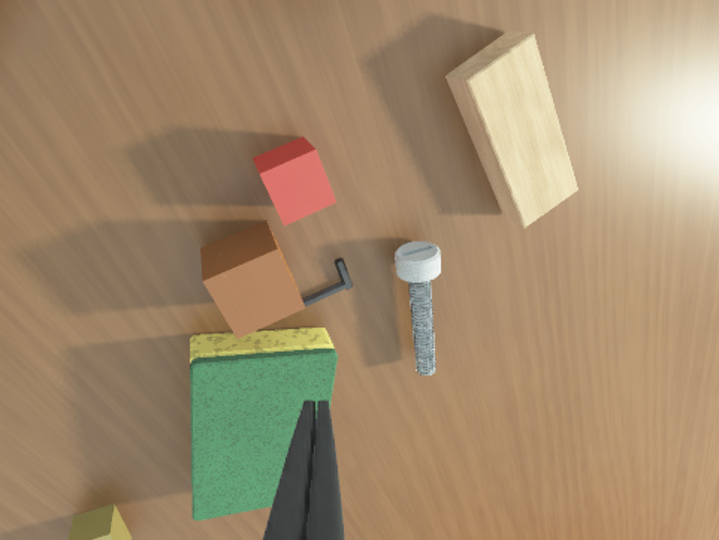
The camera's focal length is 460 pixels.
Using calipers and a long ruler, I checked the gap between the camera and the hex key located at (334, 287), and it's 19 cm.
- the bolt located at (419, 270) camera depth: 18 cm.
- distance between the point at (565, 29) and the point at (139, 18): 15 cm.
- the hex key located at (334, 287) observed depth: 19 cm.
